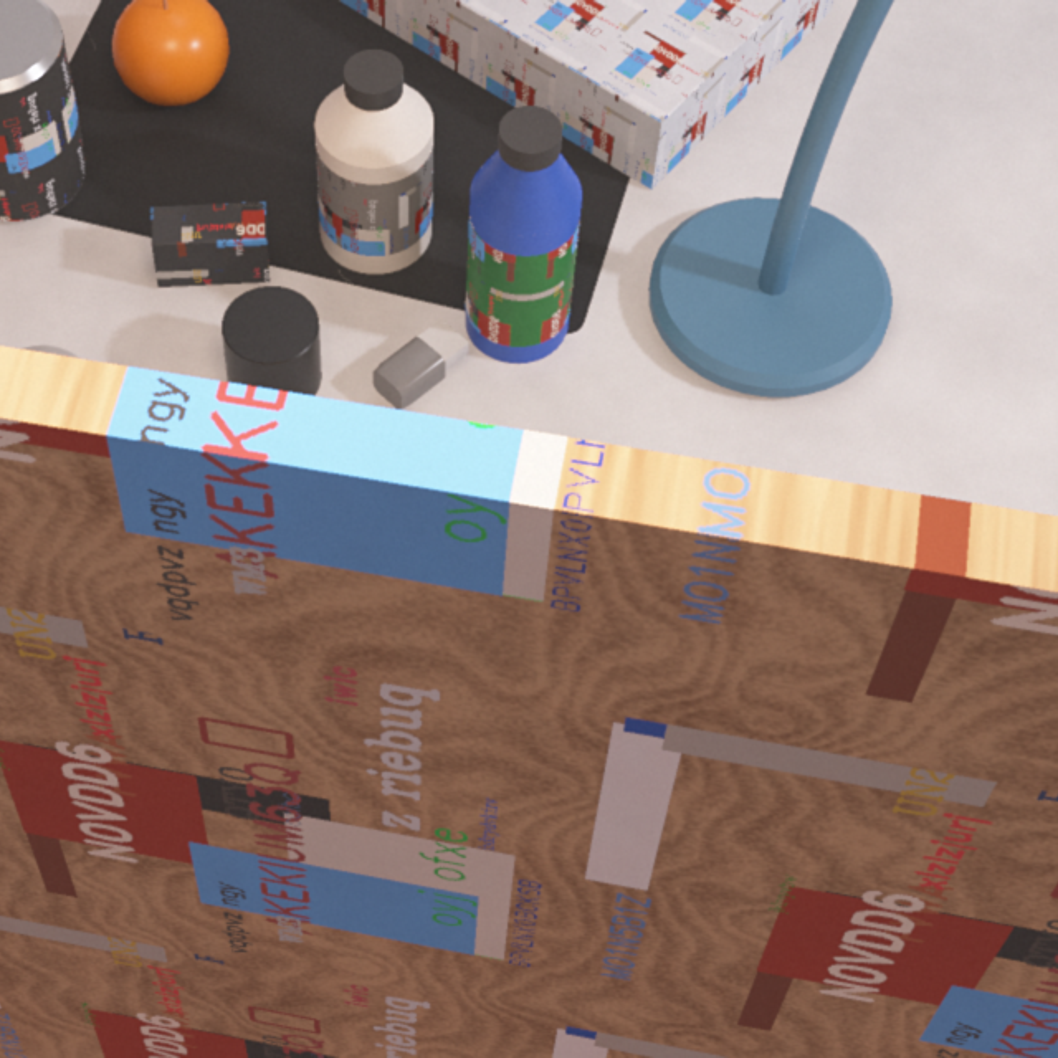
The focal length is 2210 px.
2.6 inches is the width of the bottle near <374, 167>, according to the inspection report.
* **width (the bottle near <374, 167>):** 2.6 inches.
